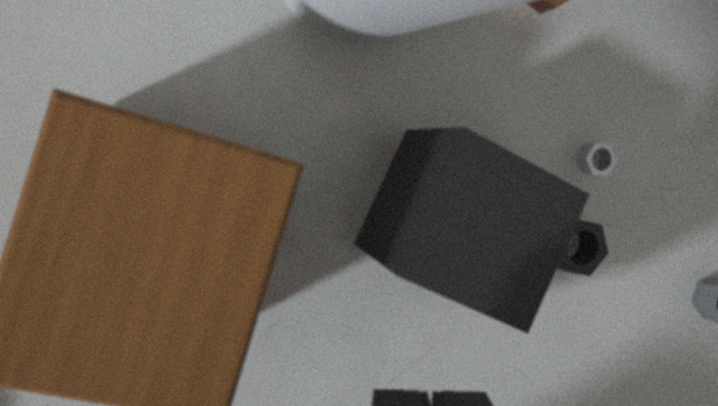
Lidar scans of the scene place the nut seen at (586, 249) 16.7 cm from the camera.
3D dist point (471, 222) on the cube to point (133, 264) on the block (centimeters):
7.1
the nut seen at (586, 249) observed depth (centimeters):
16.7
